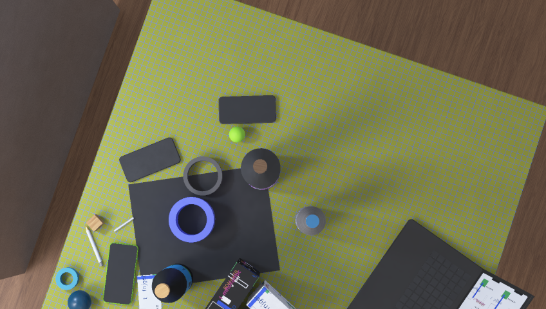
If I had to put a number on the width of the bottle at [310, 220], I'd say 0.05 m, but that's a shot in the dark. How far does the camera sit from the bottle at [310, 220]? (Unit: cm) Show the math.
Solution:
Physical size ≈ 6.6 cm
Opposite edges: (300, 230), (321, 209)
Size in the image = sqrt((321 - 300)^2 + (230 - 209)^2) = 30 px
Focal length ≈ 840 px
Distance = focal length * physical size / size in the image = 840 * 6.6 / 30 = 184.8 cm
